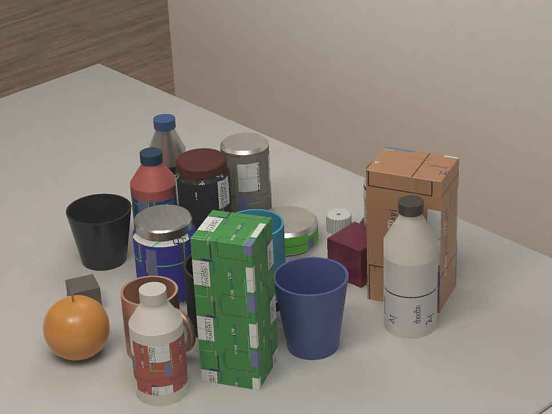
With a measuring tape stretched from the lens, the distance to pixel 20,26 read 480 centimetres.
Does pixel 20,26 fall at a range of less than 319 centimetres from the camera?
Nope
